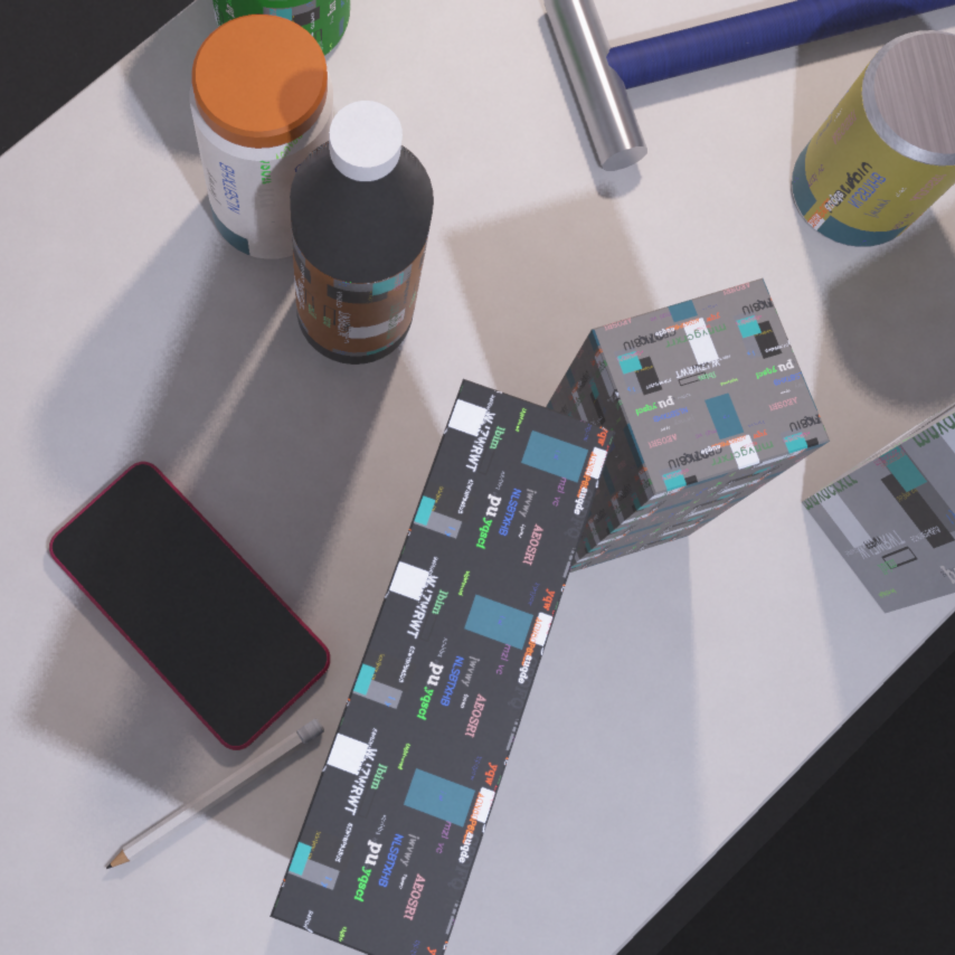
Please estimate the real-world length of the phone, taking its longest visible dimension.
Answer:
15.3 centimeters, roughly.
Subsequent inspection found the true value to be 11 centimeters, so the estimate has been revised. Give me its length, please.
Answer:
11 centimeters.
